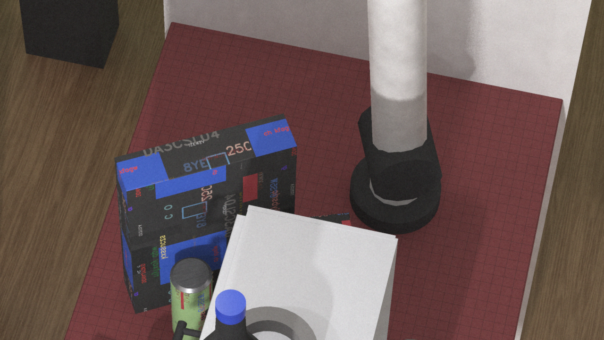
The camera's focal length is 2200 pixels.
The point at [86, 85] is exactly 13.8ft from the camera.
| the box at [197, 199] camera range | 8.8ft |
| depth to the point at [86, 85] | 13.8ft |
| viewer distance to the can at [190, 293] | 9ft |
